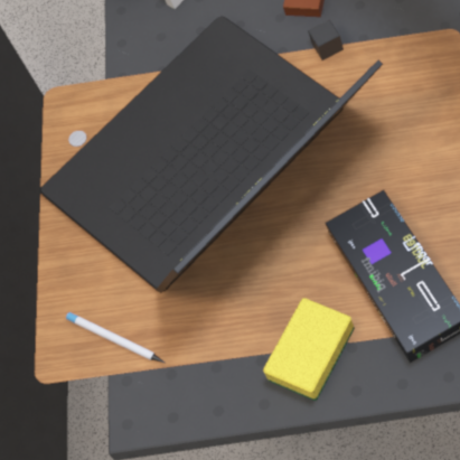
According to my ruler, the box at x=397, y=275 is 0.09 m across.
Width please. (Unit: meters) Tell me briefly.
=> 0.09 m wide.
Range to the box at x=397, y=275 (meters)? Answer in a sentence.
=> The depth is 1.96 m.
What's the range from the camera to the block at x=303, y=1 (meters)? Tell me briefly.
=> Depth: 2.21 m.
